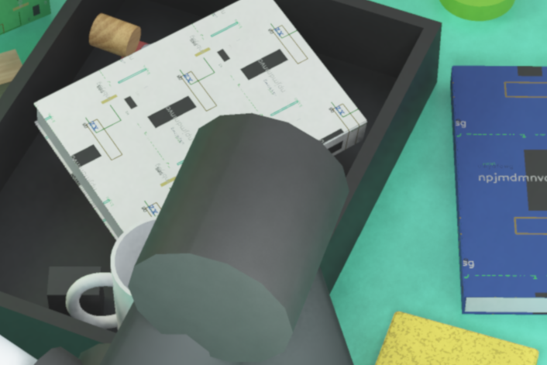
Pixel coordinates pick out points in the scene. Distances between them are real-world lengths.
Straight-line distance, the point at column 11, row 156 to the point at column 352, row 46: 31 centimetres.
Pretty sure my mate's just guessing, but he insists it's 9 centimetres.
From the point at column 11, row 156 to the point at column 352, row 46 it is 31 centimetres.
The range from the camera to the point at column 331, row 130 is 169 centimetres.
